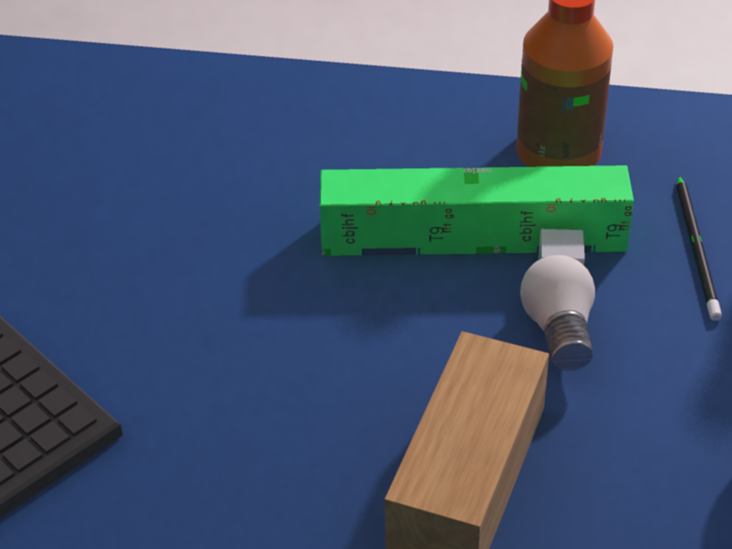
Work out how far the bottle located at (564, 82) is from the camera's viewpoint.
40.5 inches
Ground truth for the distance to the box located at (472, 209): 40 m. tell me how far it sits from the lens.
That 40 m doesn't fit this picture. I'd estimate 39.5 inches.
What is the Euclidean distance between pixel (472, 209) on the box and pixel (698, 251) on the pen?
5.9 inches
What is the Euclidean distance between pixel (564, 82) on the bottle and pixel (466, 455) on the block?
11.6 inches
